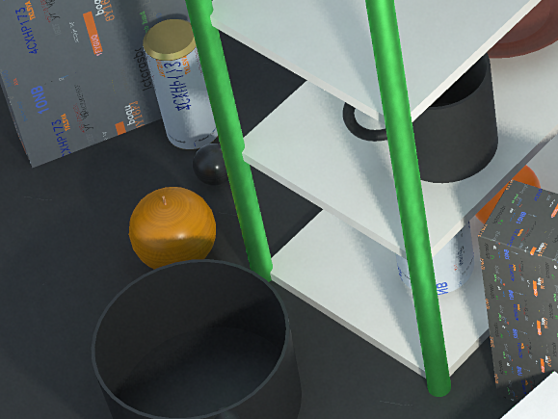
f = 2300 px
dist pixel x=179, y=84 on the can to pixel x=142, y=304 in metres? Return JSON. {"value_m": 0.24}
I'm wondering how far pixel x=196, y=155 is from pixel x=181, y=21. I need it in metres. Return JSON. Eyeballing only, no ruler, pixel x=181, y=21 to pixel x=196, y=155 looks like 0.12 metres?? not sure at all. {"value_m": 0.13}
